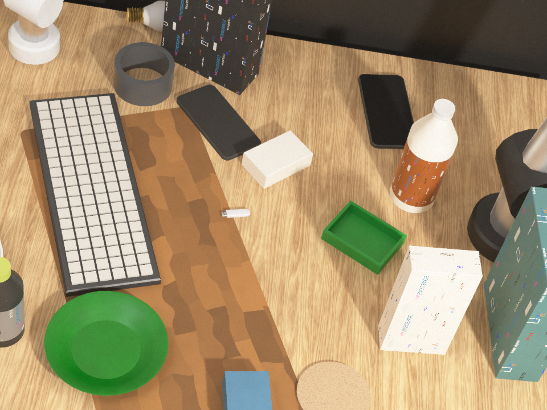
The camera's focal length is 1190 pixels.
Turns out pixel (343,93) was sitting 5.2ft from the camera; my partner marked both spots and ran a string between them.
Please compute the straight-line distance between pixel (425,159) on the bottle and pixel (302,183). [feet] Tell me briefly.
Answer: Straight line: 0.5ft.
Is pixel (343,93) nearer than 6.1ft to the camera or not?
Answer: yep
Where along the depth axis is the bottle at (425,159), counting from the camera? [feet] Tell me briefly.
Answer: The camera is 4.6ft from the bottle at (425,159).
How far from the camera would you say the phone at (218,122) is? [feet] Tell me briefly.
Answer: Depth: 5ft.
